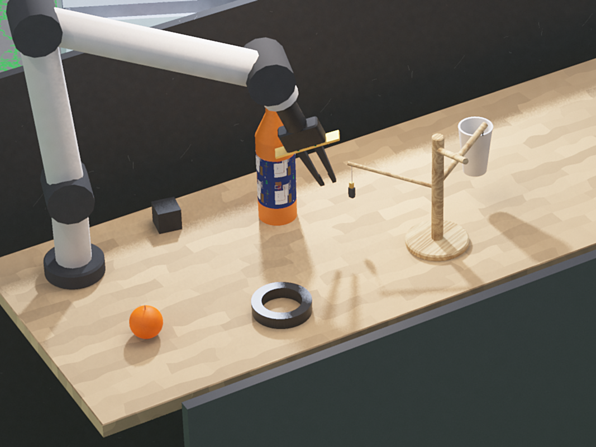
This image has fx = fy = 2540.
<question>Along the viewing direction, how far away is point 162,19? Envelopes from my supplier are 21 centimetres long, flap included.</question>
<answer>625 centimetres.</answer>
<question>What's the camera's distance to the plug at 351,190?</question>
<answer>482 centimetres.</answer>
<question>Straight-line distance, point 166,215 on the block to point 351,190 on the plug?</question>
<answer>36 centimetres.</answer>
